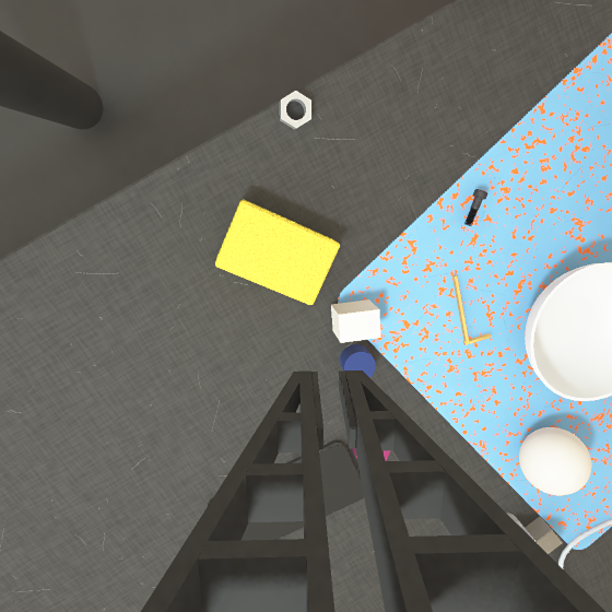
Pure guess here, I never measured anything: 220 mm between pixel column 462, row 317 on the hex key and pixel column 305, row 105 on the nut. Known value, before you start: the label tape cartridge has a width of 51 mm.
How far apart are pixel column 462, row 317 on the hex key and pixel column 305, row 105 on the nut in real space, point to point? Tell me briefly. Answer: Just about 247 mm.
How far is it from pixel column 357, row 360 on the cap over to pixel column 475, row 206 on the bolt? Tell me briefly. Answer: I get 179 mm.
